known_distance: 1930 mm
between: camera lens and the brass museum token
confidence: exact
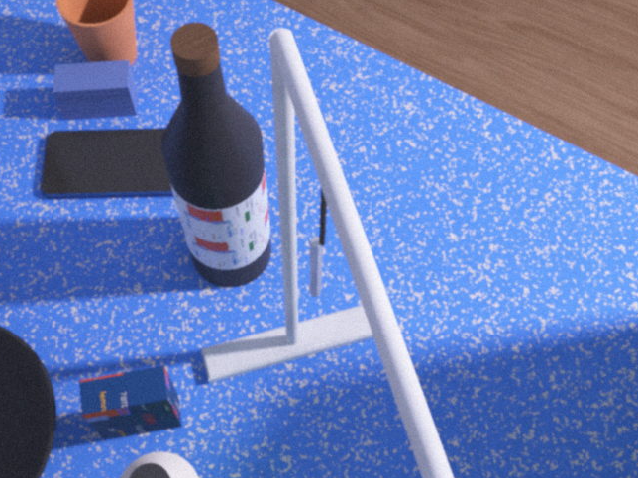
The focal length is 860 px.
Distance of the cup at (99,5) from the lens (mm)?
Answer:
882 mm
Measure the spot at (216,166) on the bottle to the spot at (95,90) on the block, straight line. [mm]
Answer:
278 mm
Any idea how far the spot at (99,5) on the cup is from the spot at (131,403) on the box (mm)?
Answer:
440 mm
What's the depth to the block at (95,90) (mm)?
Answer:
833 mm
